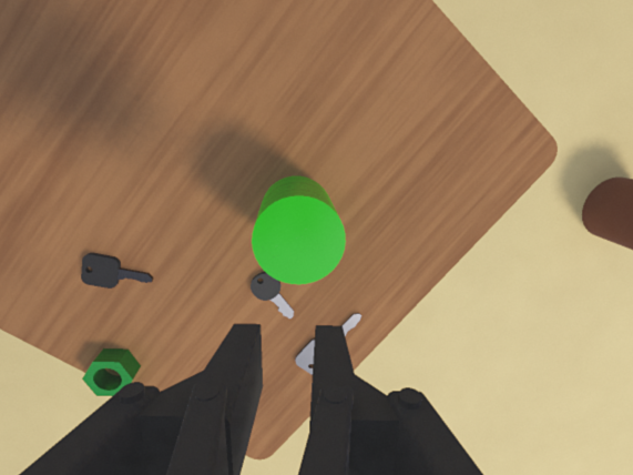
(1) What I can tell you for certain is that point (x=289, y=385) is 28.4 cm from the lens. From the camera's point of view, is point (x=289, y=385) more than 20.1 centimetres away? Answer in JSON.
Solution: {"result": true}
